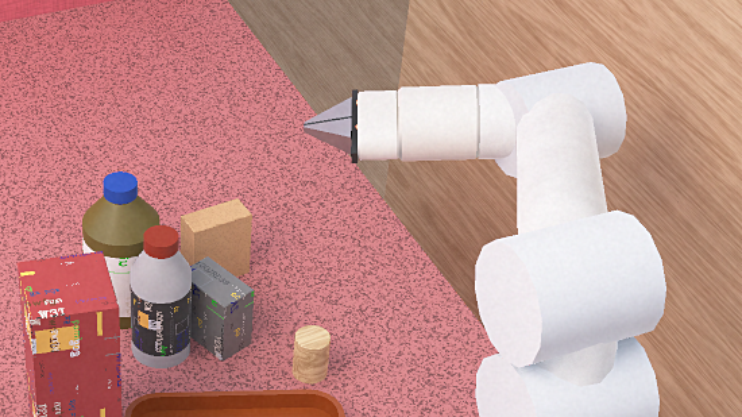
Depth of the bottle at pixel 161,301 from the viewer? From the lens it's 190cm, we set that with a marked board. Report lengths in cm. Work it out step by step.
Distance from the camera ≈ 190.0 cm (your figure)
There's nothing to calculate: the depth is 190.0 cm.
